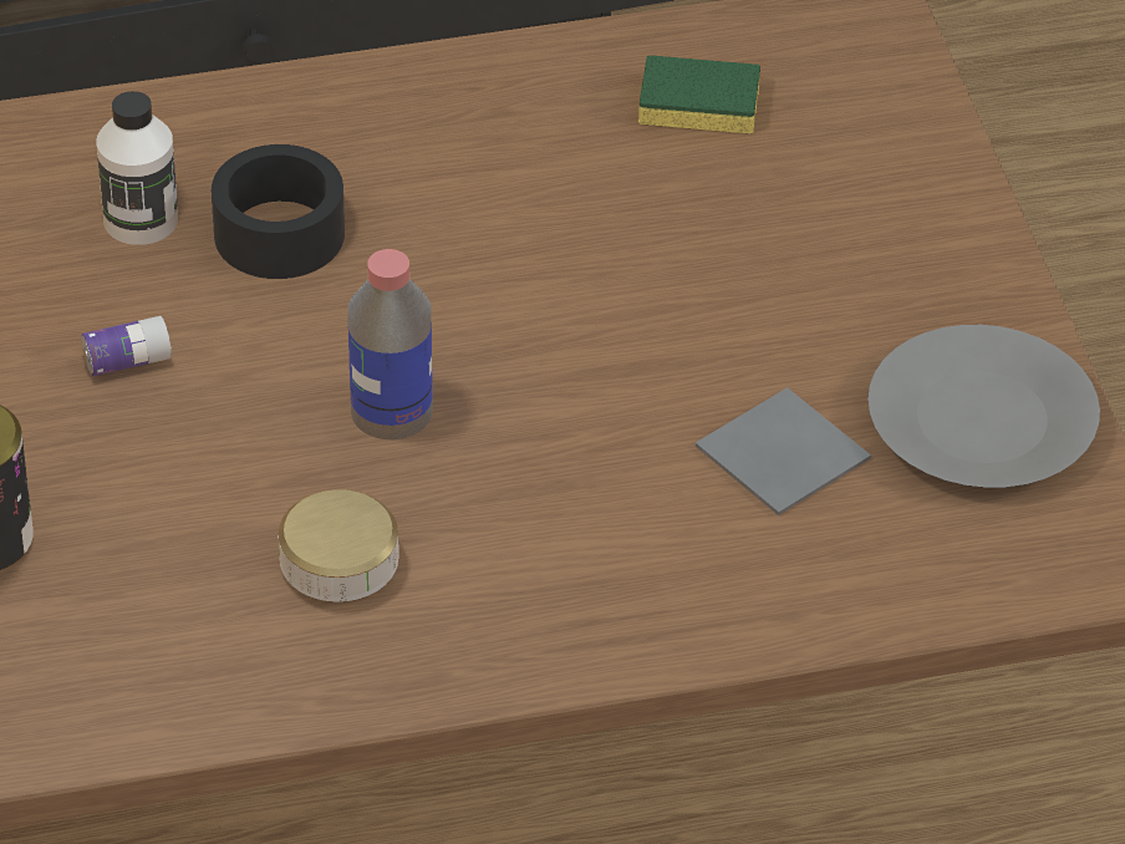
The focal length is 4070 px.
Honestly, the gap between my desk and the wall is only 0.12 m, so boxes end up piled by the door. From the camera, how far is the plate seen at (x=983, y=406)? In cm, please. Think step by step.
Actual size ≈ 16.8 cm
Opposite edges: (869, 405), (1098, 405)
Apparent size = 1098 − 869 = 229 px
Distance from the camera = focal length × actual size ÷ apparent size = 4070 × 16.8 ÷ 229 = 298.6 cm
